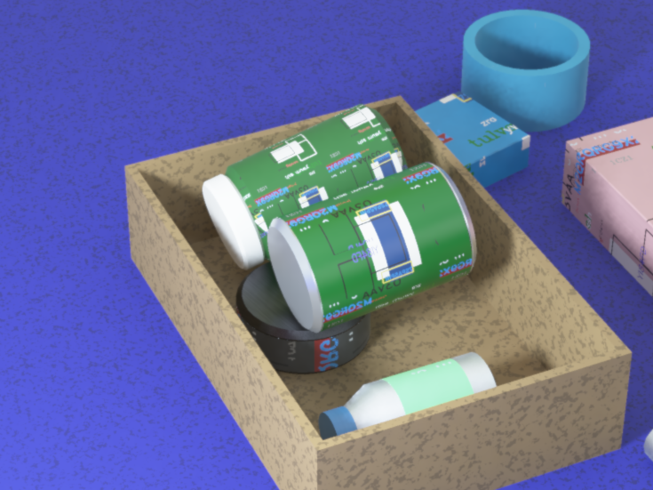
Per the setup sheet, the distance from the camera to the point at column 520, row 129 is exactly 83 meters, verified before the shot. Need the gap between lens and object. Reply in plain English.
83 meters can't be right. It looks like about 1.53 meters.

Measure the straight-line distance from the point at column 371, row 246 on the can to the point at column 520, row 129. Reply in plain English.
Straight line: 0.32 meters.

